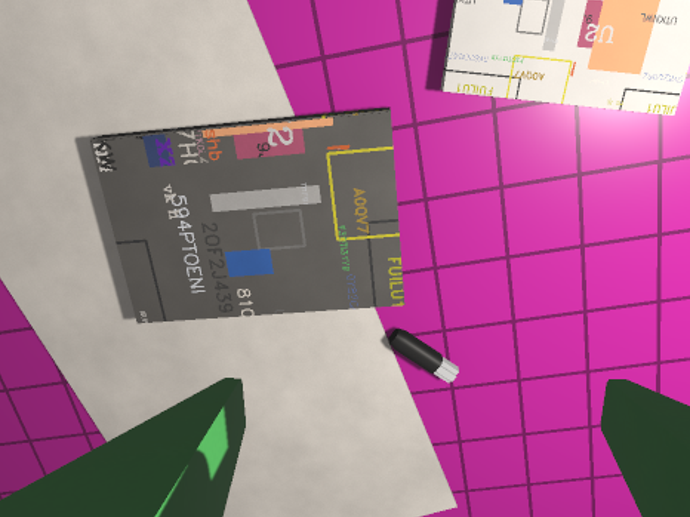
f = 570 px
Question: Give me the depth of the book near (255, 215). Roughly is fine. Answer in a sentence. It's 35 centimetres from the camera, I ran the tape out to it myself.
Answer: It's 35 centimetres away.

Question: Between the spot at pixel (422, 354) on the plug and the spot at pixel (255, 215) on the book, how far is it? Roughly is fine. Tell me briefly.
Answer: 14 centimetres

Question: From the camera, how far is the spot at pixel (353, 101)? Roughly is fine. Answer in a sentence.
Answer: It's 34 centimetres away.

